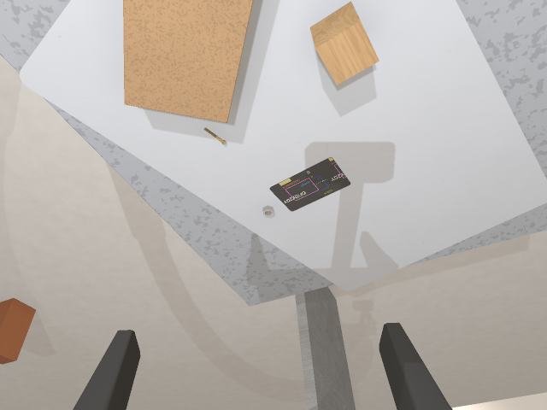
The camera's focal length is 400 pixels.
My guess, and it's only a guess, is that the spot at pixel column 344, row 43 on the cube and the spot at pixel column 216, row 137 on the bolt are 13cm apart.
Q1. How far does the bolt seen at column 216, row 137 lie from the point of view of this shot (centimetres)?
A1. That's 41.9cm.

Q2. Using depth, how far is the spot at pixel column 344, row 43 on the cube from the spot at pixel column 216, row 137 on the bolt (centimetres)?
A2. Around 16.6cm, point to point.

